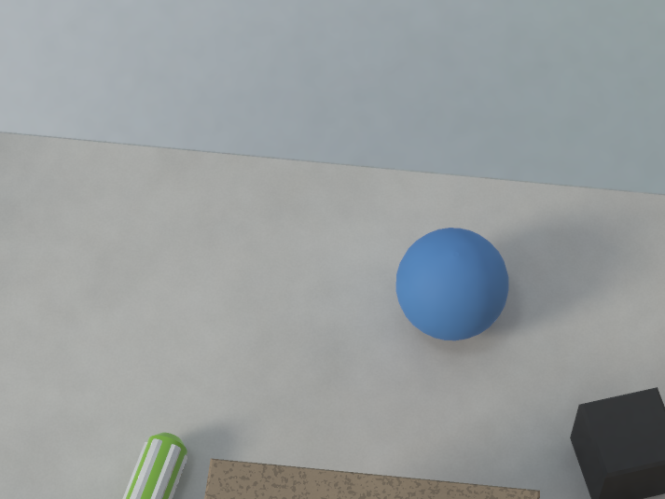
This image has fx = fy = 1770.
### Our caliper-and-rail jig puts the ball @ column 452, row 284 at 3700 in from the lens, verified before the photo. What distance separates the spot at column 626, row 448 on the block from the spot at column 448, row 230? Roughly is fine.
Approx. 4 in

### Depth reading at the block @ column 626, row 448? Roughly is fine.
Approx. 25 in

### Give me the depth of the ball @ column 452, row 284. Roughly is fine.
I think there's been a mix-up: it looks like 26 in, not 3700 in.

